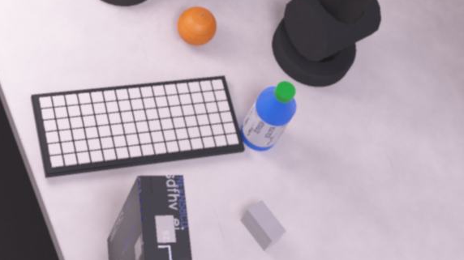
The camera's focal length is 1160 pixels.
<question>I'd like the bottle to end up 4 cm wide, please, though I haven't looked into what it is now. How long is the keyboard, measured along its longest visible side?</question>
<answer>Somewhere around 30 cm.</answer>
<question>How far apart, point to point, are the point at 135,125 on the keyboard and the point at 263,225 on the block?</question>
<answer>Close to 24 cm.</answer>
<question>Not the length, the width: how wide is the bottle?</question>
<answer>I'd say 6 cm.</answer>
